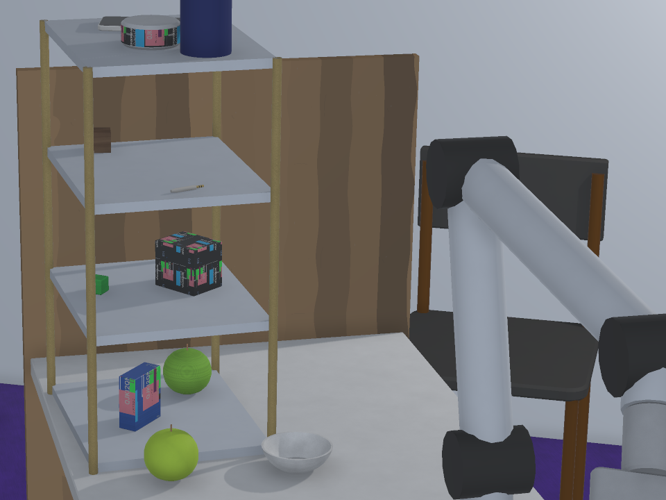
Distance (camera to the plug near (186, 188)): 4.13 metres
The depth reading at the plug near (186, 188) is 4.13 metres.
